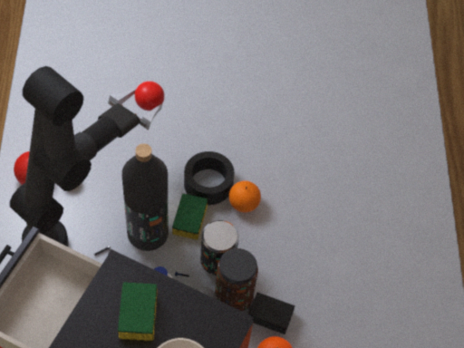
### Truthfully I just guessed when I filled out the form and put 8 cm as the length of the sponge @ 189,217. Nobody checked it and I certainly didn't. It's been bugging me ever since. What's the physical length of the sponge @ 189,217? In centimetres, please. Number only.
9

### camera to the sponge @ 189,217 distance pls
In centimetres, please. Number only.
186

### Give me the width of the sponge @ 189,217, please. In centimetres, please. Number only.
6

